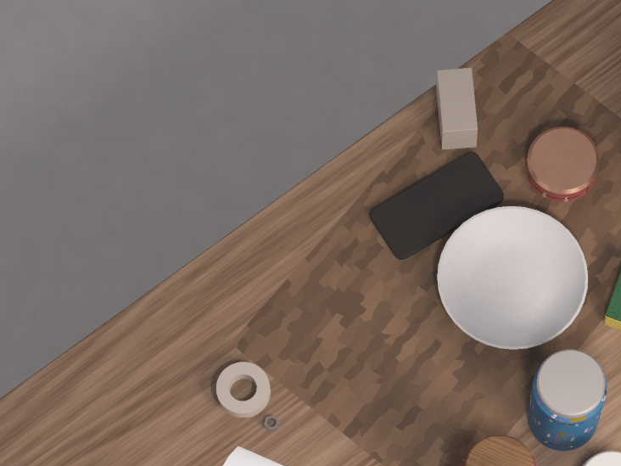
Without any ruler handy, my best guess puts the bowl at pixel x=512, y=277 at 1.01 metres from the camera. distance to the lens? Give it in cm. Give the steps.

Actual size ≈ 17.3 cm
Edges: (460, 225), (564, 329)
Size in the image = √((564 - 460)² + (329 - 225)²) = 147 px
Focal length ≈ 2410 px
Distance from the camera = focal length · actual size / size in the image = 2410 · 17.3 / 147 = 283.6 cm
